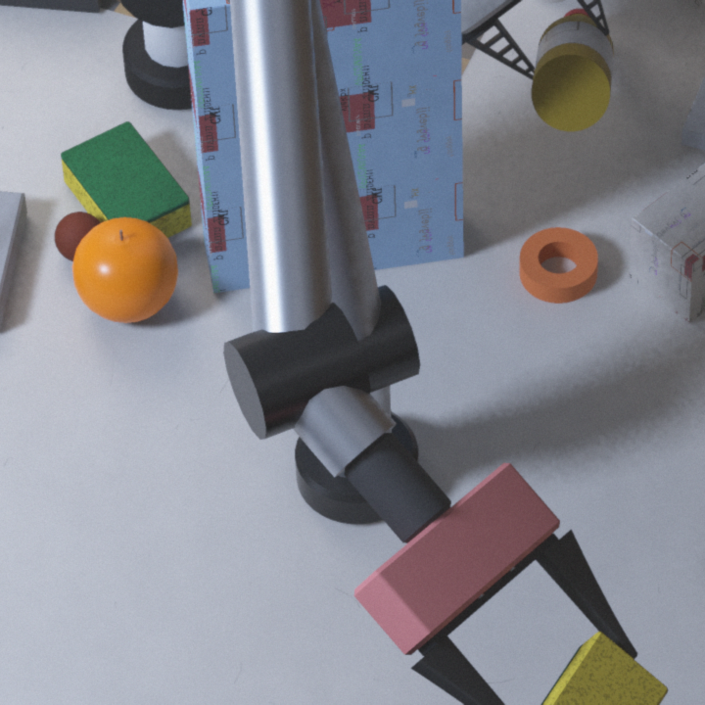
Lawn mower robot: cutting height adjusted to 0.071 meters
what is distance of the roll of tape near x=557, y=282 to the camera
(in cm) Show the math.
True size ≈ 6.0 cm
Edge pixels: (519, 265), (596, 265)
Size in the image = 596 - 519 = 77 px
Focal length ≈ 4160 px
Distance from the camera = focal length · true size / size in the image = 4160 · 6.0 / 77 = 324.2 cm
